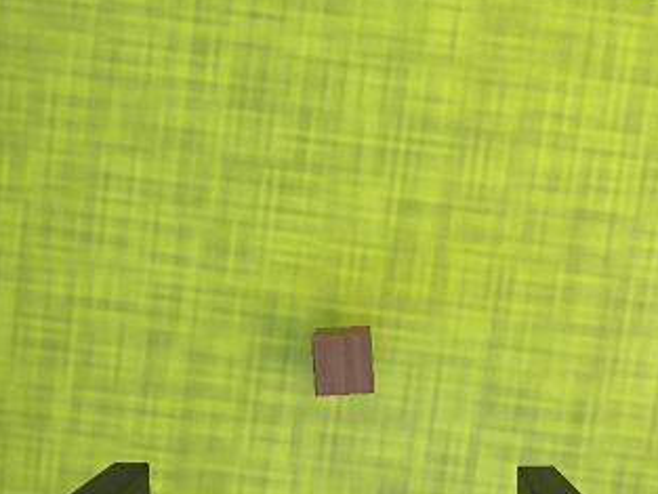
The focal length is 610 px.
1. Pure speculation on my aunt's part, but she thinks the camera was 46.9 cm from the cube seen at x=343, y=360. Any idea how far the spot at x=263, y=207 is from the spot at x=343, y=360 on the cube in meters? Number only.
0.071
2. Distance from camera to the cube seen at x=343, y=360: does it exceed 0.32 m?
No
